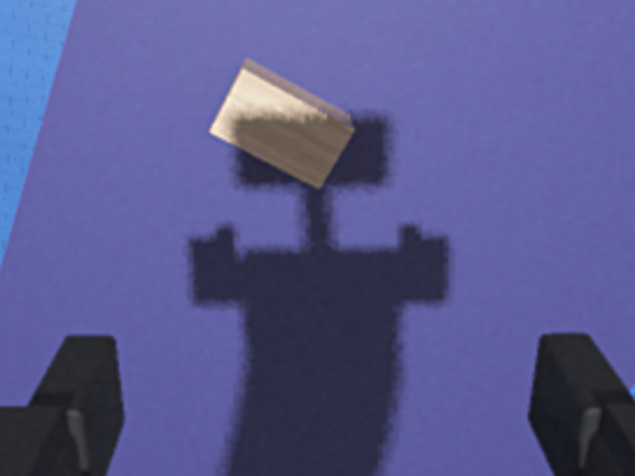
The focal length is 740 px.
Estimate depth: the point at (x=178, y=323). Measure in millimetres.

453 mm

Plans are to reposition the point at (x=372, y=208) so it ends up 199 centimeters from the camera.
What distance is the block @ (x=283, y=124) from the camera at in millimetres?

372 mm

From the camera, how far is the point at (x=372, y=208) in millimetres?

427 mm

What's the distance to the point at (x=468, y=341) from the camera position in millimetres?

465 mm

